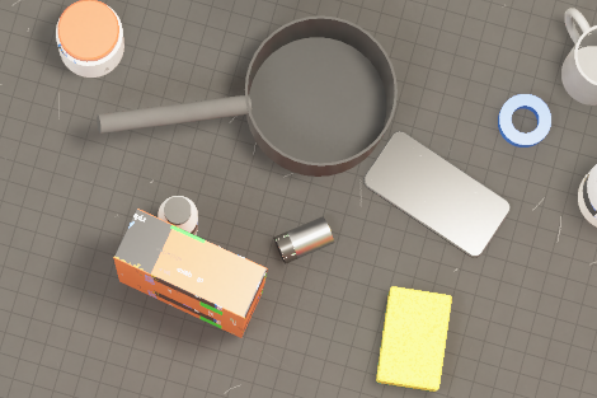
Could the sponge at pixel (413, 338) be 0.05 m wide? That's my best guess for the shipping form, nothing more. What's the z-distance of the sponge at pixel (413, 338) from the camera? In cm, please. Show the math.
Physical size ≈ 7.1 cm
Edge pixels: (382, 334), (445, 343)
Size in the image = √((445 − 382)² + (343 − 334)²) = 64 px
Focal length ≈ 2680 px
Depth = focal length × physical size / size in the image = 2680 × 7.1 / 64 = 297.3 cm
